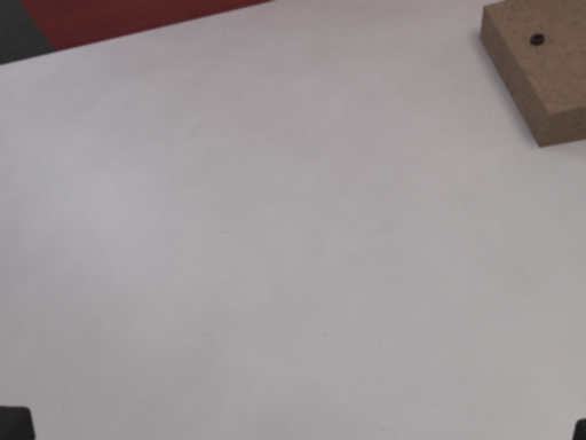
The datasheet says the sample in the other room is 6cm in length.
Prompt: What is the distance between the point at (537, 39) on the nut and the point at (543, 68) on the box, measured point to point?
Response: Roughly 3.2cm in a straight line.

